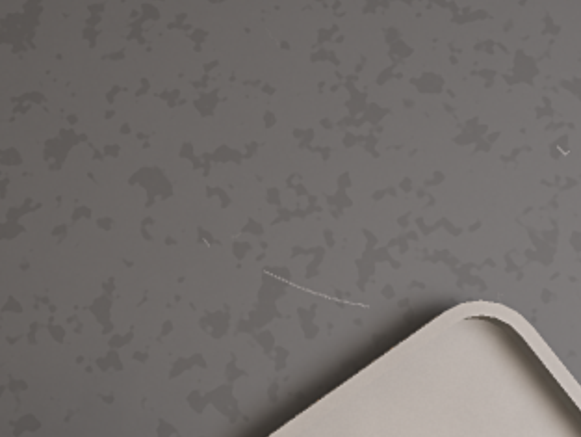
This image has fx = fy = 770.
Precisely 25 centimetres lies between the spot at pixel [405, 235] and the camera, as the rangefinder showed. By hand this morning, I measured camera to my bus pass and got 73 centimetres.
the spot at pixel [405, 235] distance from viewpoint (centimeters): 25
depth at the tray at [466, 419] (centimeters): 23.4
